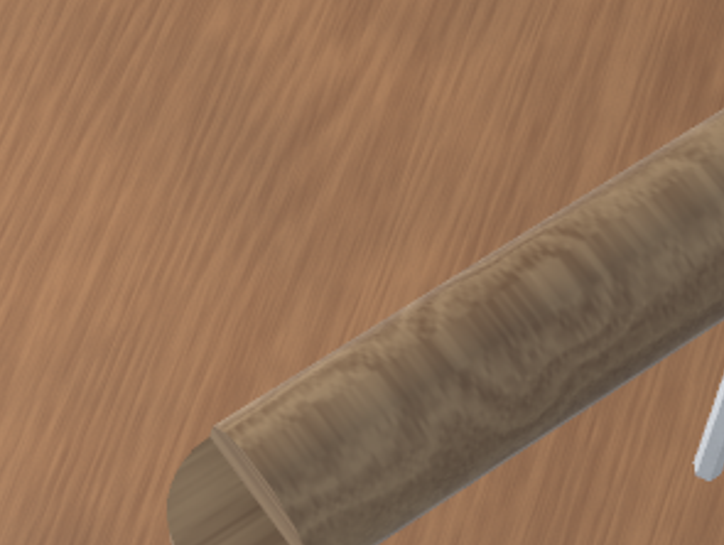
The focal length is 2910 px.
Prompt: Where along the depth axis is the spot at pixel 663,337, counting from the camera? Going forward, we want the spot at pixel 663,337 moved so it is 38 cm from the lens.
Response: The spot at pixel 663,337 sits about 37.2 cm away.

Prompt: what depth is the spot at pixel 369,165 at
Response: Approximately 89 cm.

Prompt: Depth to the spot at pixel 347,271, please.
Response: 87.3 cm or so.

